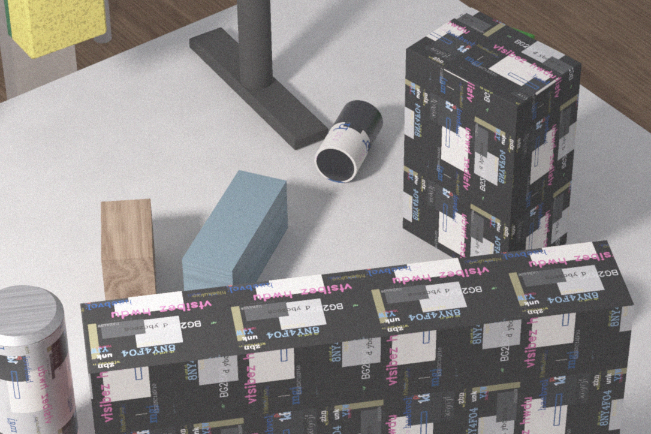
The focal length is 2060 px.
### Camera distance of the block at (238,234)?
1.41 metres

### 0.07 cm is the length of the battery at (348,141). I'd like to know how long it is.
0.07 cm can't be right. It looks like about 0.07 metres.

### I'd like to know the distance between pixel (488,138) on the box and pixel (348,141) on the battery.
0.17 metres

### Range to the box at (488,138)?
1.37 metres

